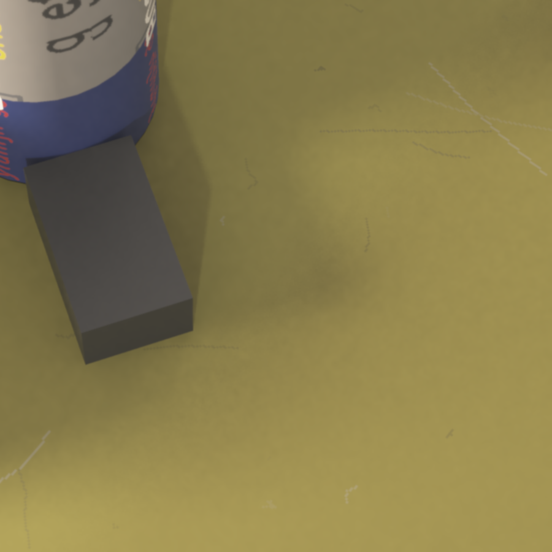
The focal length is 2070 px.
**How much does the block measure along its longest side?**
5.8 cm

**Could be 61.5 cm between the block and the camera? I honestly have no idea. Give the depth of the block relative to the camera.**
56.9 cm

